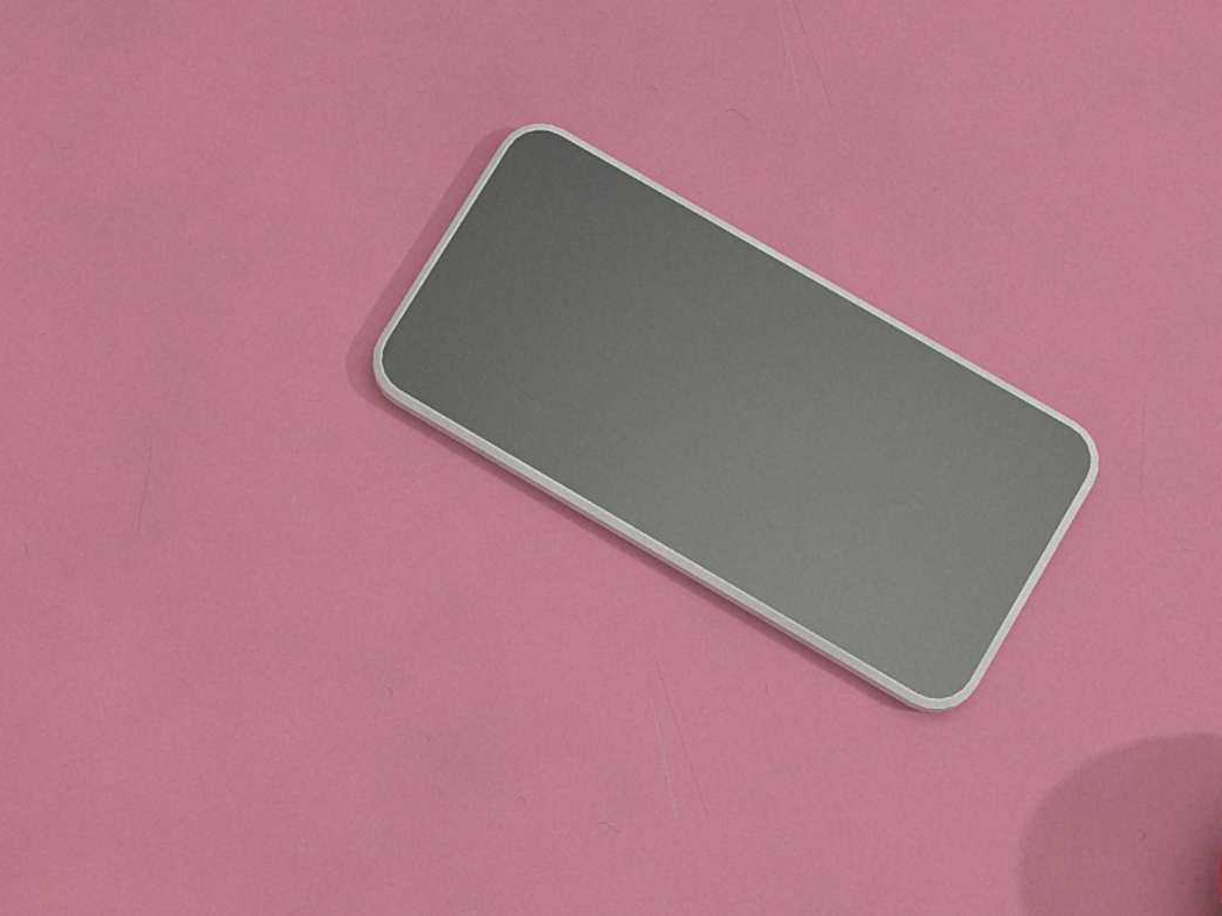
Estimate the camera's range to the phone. 0.765 meters
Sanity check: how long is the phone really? 0.153 meters
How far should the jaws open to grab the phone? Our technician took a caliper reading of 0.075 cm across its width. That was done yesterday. 0.075 cm can't be right. It looks like about 0.075 meters.
